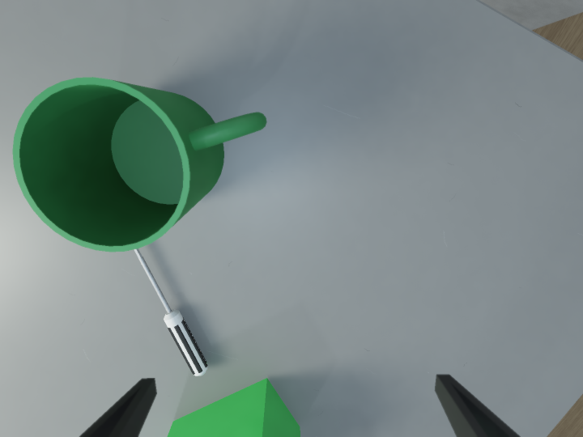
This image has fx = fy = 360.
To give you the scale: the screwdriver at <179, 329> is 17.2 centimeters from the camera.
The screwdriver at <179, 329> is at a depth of 17.2 centimeters.
